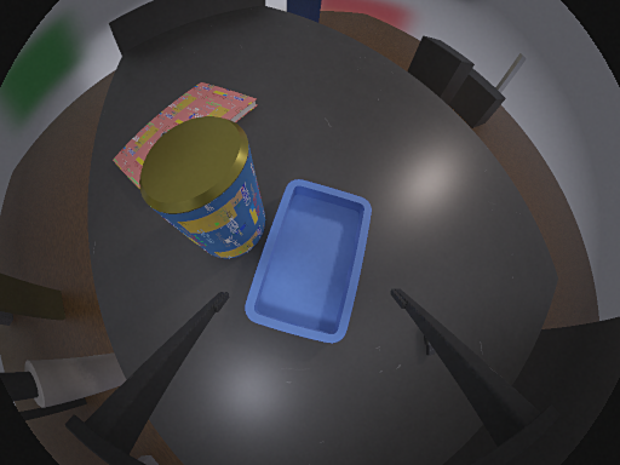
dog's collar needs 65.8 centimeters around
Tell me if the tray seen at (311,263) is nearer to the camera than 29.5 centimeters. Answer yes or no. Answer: Yes.
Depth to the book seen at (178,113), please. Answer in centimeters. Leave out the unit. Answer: 24.4
